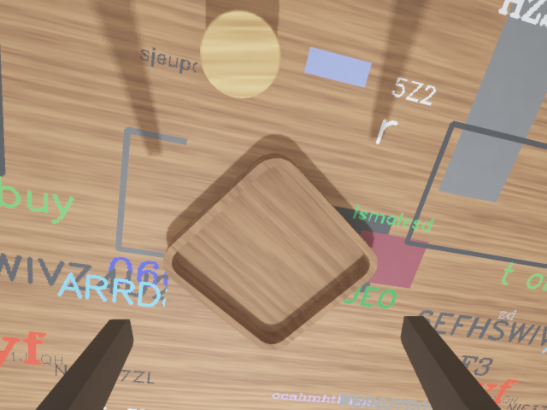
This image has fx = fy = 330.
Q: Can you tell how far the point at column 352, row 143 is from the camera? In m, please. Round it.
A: Looks like 0.19 m.
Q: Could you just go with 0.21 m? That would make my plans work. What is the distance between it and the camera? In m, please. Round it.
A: It's 0.19 m away.
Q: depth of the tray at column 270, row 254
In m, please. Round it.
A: The tray at column 270, row 254 sits about 0.2 m away.
